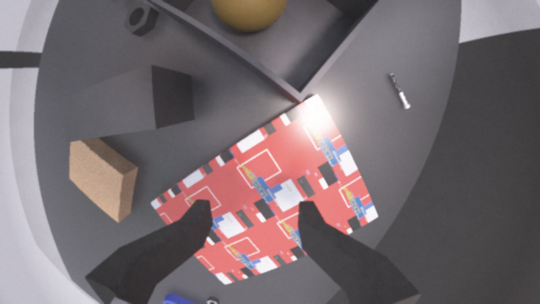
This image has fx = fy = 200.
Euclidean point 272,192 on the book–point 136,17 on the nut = 22.9 centimetres
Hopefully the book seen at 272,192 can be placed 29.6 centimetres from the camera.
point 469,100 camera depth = 36.7 centimetres
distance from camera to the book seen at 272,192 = 16.8 centimetres
